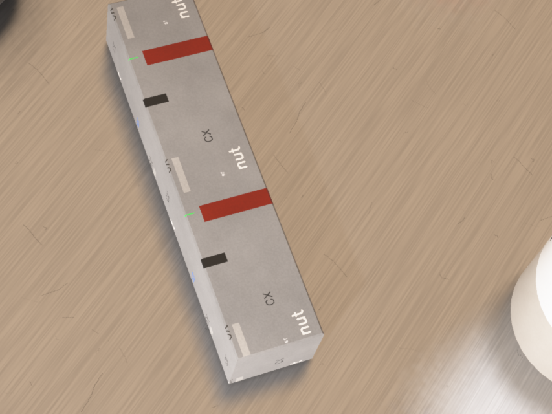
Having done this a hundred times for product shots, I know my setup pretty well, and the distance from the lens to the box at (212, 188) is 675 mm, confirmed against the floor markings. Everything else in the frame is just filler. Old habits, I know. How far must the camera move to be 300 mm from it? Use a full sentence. That would be 375 mm.
